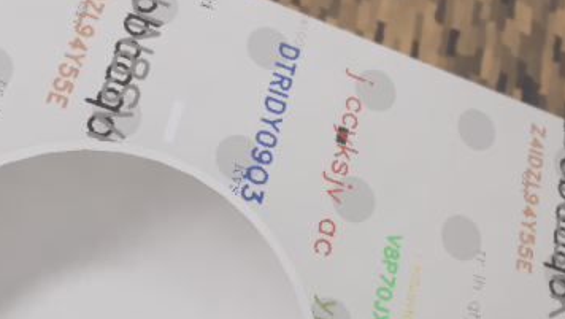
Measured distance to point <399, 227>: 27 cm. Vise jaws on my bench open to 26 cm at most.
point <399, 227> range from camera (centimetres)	27
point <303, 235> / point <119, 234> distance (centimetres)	7
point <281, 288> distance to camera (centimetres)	21
